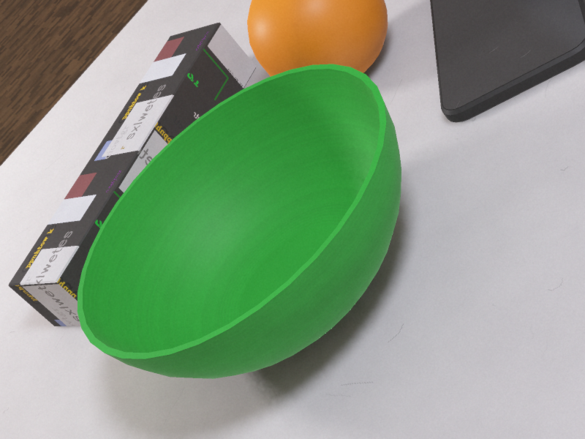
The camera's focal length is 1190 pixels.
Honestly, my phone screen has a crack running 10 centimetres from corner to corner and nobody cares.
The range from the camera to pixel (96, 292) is 54 centimetres.
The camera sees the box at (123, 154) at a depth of 66 centimetres.
